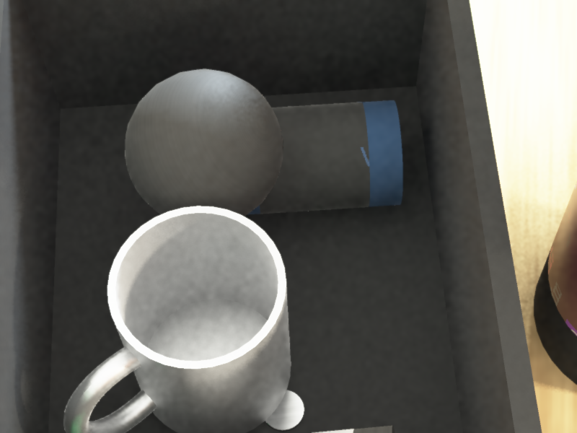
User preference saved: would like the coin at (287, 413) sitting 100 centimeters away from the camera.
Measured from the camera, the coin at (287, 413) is 52 centimeters away.
